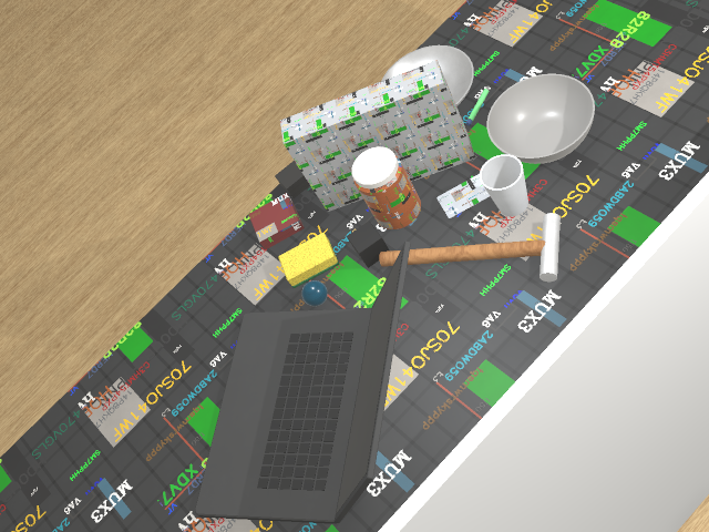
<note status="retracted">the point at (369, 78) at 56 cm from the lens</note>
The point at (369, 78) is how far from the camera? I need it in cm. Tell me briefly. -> 284 cm, roughly.
